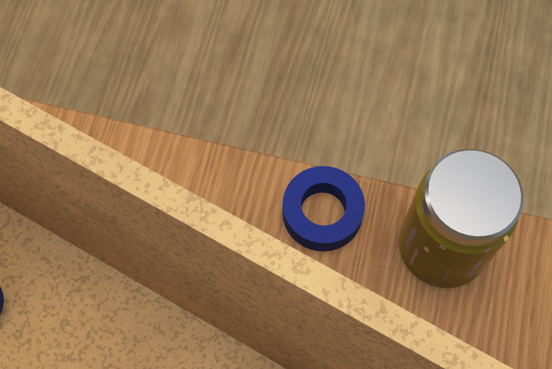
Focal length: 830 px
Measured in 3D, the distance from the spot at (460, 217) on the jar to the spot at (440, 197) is 0.6 inches.
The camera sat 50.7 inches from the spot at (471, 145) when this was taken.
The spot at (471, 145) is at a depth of 50.7 inches.
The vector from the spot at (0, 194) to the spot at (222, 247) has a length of 9.6 inches.
